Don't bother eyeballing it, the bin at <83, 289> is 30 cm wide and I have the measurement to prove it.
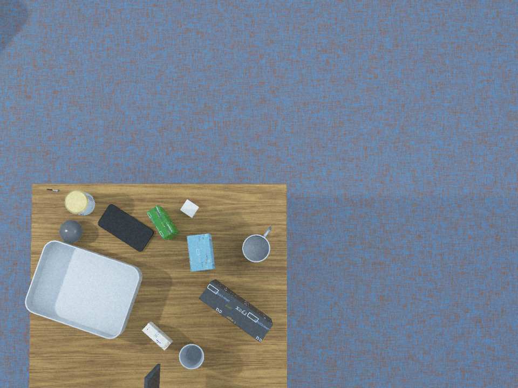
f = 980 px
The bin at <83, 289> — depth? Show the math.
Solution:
Physical size ≈ 30.0 cm (from the question)
Edges: (34, 272), (132, 306)
Size in the image = √((132 - 34)² + (306 - 272)²) = 104 px
Depth = focal length × physical size / size in the image = 980 × 30.0 / 104 = 282.7 cm
